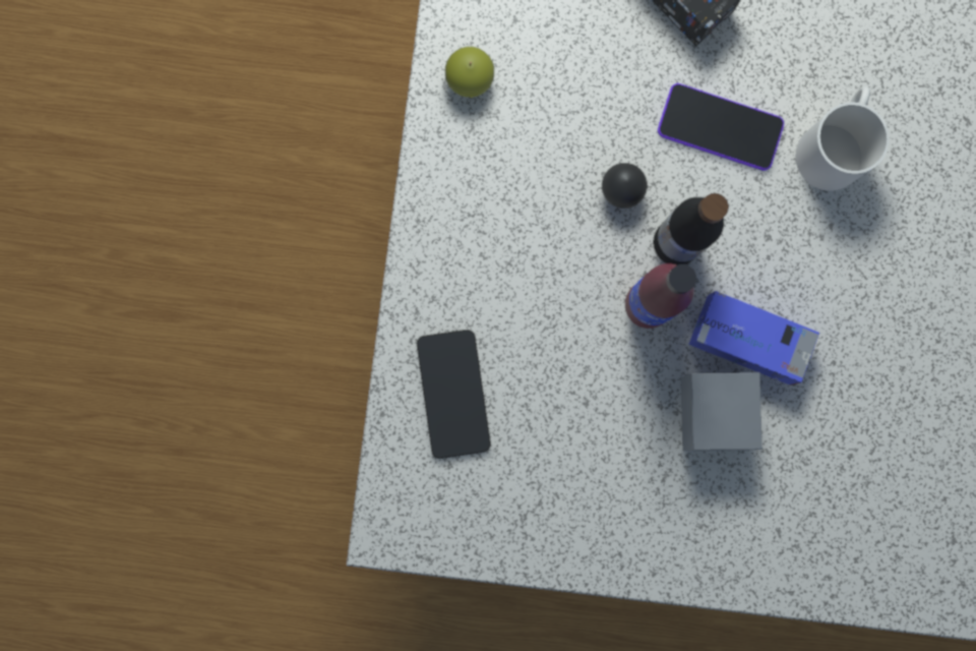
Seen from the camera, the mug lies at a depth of 171 cm.
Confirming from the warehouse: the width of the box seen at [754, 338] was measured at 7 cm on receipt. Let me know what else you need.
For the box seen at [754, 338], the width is 7 cm.
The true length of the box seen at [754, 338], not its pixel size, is 14 cm.
